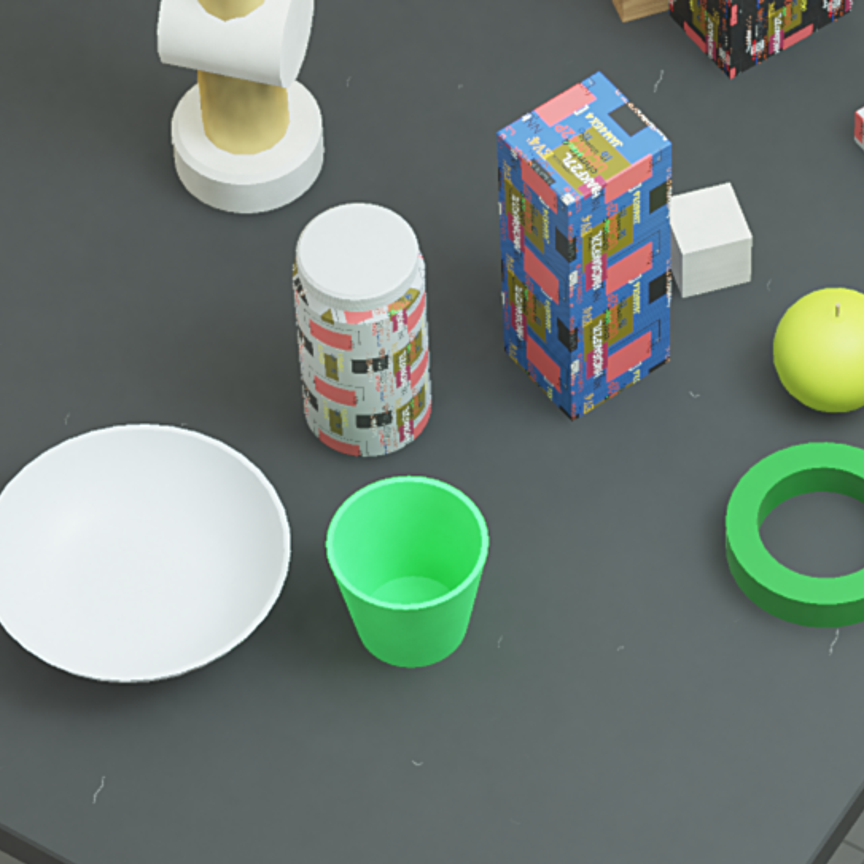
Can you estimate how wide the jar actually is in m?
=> 0.07
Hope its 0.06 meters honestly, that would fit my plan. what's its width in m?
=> 0.07
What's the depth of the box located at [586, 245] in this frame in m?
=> 2.92
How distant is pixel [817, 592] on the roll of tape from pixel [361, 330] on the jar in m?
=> 0.29
